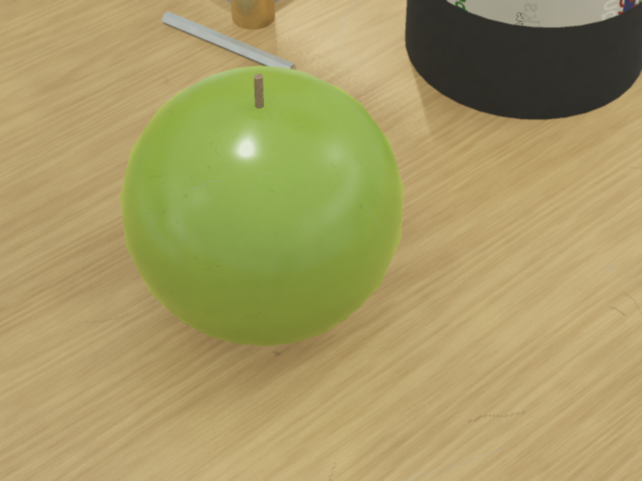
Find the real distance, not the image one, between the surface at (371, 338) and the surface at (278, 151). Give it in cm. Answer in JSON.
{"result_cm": 7.8}
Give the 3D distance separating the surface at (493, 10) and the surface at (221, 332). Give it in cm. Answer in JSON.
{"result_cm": 15.1}
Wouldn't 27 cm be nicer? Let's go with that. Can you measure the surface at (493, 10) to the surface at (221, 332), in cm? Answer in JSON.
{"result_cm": 15.1}
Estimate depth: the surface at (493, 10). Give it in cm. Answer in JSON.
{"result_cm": 49.1}
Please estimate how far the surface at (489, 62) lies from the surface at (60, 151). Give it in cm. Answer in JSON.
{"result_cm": 14.8}
